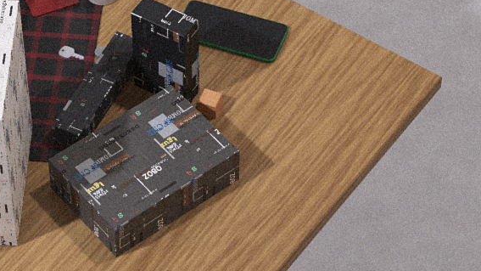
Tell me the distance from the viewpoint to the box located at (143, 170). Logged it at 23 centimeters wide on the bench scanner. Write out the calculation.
Physical size ≈ 23.0 cm, as given
Endpoints: (75, 213), (212, 125)
Size in the image = sqrt((212 - 75)^2 + (213 - 125)^2) = 163 px
Focal length ≈ 2240 px
Depth = focal length * physical size / size in the image = 2240 * 23.0 / 163 = 316.1 cm
